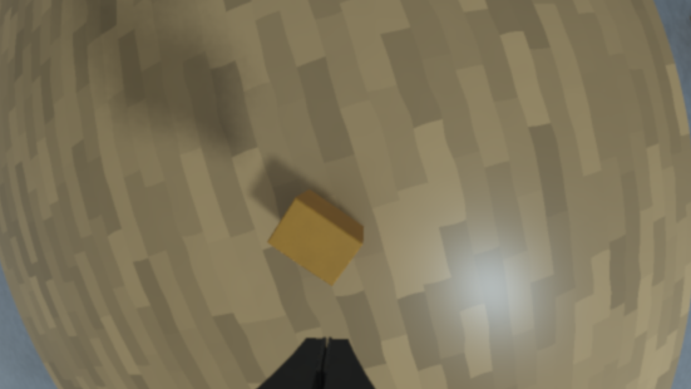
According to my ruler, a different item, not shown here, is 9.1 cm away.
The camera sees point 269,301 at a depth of 25.6 cm.
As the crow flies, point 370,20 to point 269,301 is 23.9 cm.
